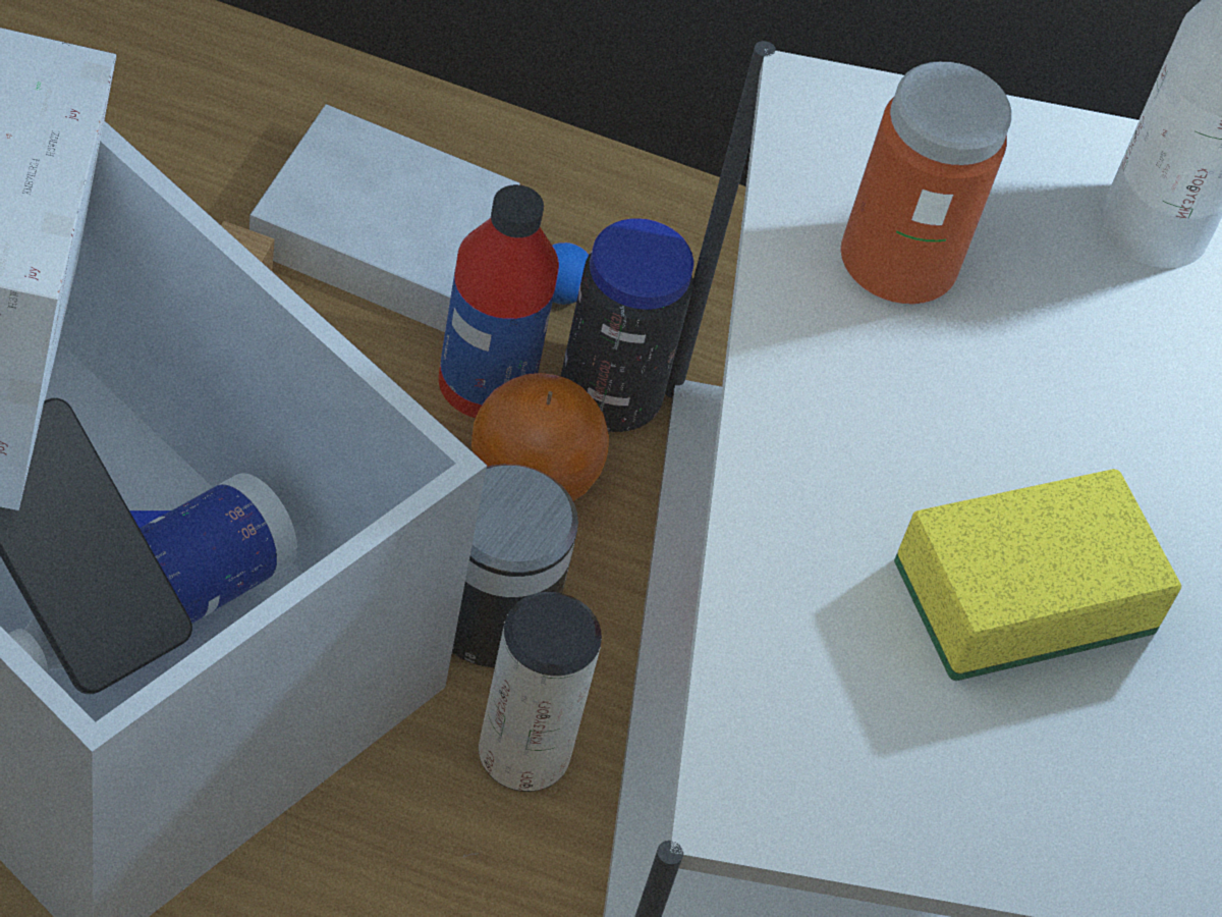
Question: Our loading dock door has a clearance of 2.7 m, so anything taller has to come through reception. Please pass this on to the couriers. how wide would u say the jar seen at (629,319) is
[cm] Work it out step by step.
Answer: Distance ≈ 165.7 cm
Edges: (574, 311), (678, 337)
Span in pixels = √((678 - 574)² + (337 - 311)²) = 107 px
Focal length ≈ 2750 px
Actual span = distance × span in pixels / focal length = 165.7 × 107 / 2750 = 6.4 cm
